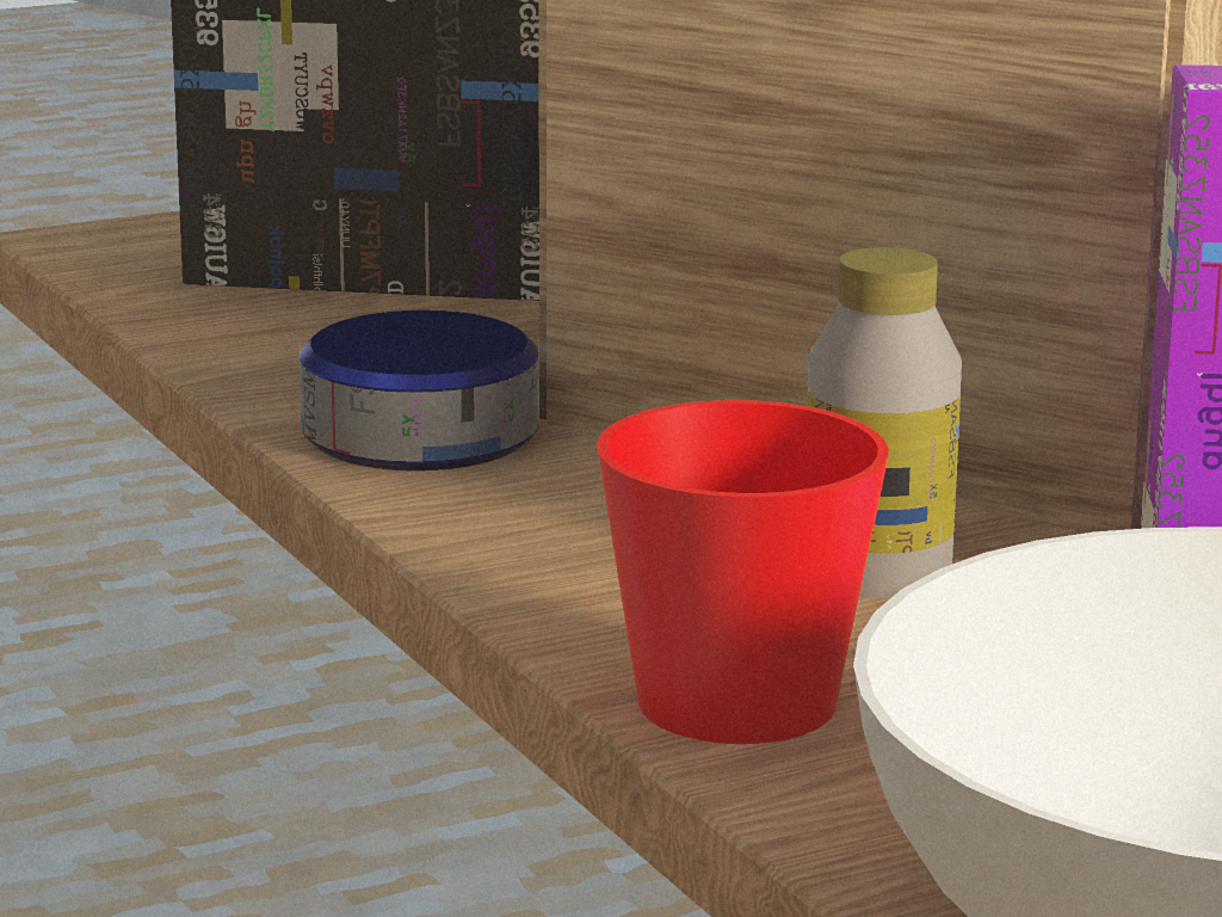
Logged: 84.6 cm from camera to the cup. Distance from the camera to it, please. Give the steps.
Distance = 84.6 cm (as stated)
So the depth is 84.6 cm.
